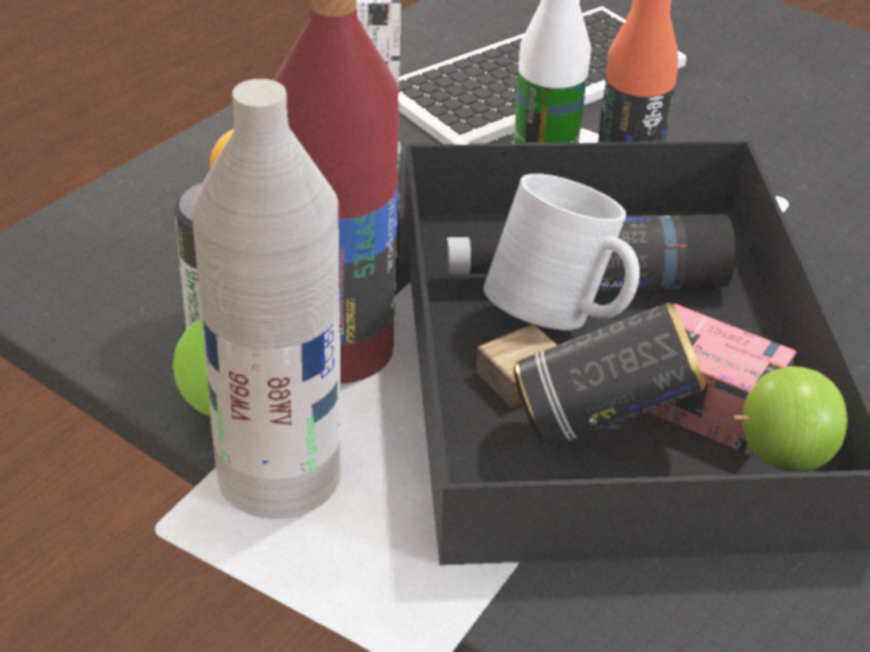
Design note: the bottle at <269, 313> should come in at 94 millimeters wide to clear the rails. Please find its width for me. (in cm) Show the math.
Distance: about 87.0 cm
Endpoints: (200, 299), (337, 297)
Size in the image = sqrt((337 - 200)^2 + (299 - 297)^2) = 137 px
Focal length: about 1400 px
Real size = distance * size in the image / focal length = 87.0 * 137 / 1400 = 8.5 cm
